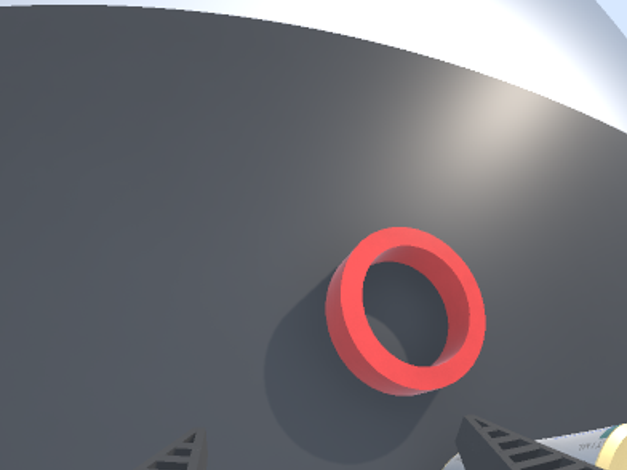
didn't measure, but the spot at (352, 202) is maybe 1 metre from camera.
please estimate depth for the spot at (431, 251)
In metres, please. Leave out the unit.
0.269
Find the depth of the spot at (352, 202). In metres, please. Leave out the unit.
0.298
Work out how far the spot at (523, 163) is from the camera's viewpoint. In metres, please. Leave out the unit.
0.395
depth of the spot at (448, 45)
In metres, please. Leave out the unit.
1.898
